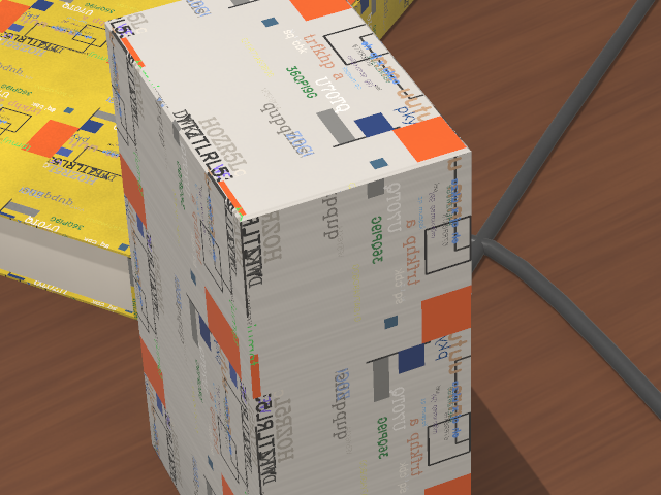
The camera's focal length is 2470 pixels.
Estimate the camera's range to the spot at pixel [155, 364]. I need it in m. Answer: 0.752
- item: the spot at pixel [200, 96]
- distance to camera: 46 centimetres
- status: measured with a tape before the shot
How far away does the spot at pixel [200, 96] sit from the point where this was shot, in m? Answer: 0.46
